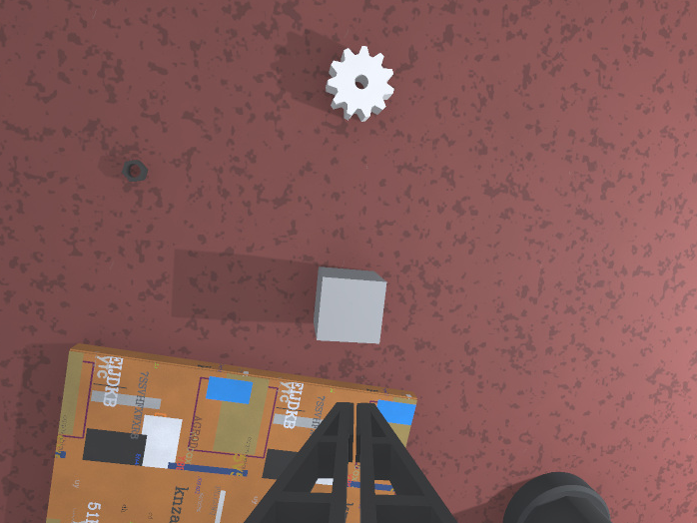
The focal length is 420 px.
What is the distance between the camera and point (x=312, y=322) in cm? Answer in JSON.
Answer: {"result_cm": 31.1}
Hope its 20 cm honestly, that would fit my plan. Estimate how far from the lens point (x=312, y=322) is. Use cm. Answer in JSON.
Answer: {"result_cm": 31.1}
